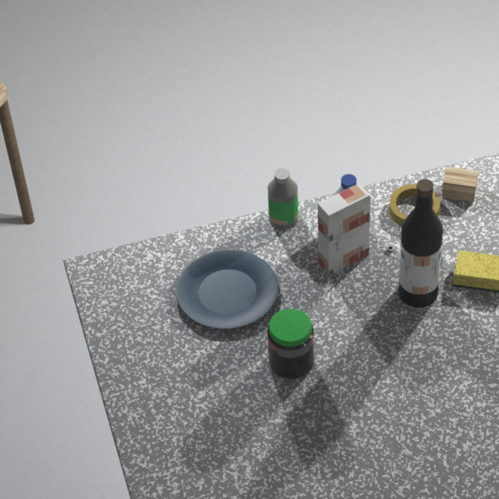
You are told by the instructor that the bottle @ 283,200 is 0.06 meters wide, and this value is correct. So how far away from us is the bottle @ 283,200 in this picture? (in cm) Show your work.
True span: about 6.0 cm (your figure)
Endpoints: (268, 199), (298, 198)
Span in the image = sqrt((298 - 268)^2 + (199 - 198)^2) = 30 px
Focal length: about 1530 px
Distance from the camera = focal length * true span / span in the image = 1530 * 6.0 / 30 = 306.0 cm
